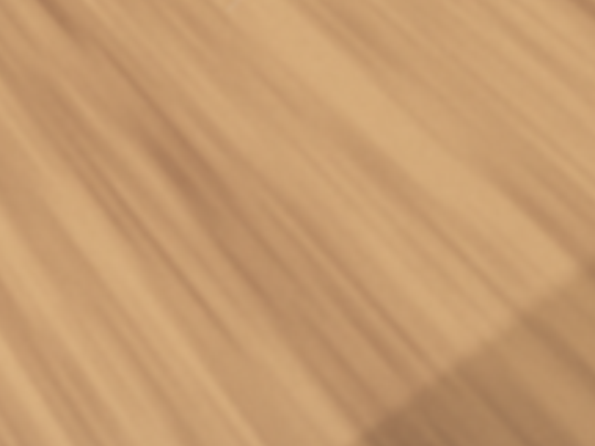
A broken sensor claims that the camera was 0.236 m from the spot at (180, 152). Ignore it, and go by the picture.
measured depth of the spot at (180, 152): 0.107 m
